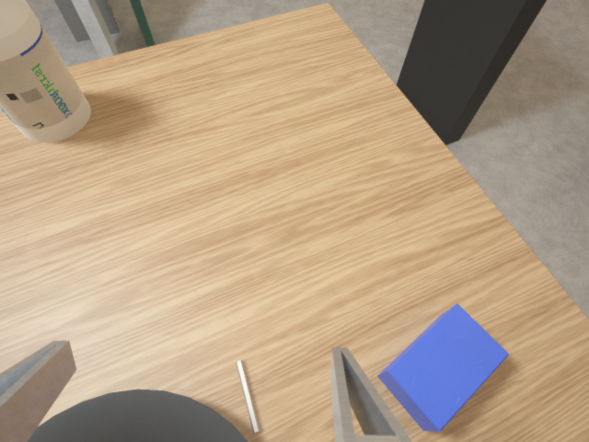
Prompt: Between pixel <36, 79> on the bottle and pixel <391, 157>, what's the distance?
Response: 24.8 centimeters.

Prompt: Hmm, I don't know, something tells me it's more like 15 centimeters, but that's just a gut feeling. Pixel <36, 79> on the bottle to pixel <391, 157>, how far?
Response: 24.8 centimeters.

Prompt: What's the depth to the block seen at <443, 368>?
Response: 18.3 centimeters.

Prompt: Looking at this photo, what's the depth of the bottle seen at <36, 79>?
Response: 23.7 centimeters.

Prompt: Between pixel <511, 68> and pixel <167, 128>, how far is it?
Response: 186.6 centimeters.

